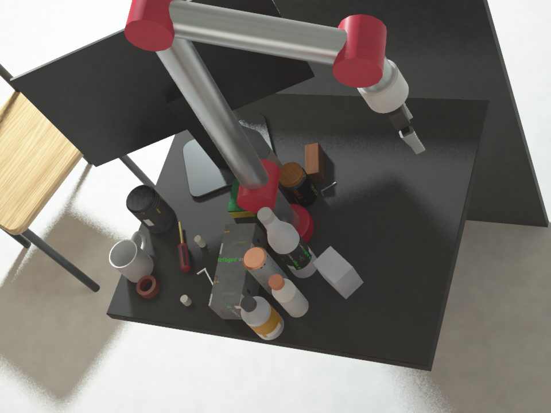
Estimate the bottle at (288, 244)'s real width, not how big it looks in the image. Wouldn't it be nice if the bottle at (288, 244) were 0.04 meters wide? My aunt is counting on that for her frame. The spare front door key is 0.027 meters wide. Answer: 0.06 meters
